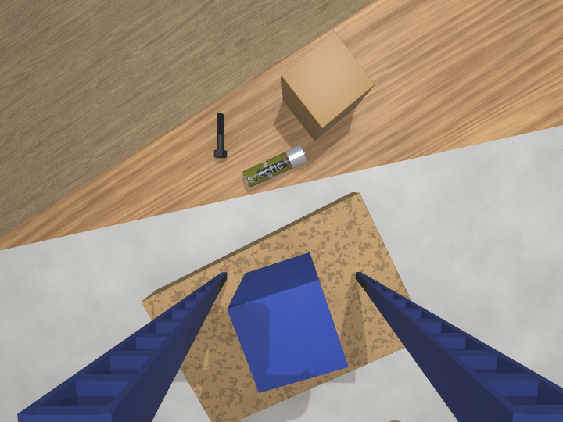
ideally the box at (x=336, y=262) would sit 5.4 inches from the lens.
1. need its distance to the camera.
6.8 inches
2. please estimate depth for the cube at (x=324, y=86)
5.6 inches
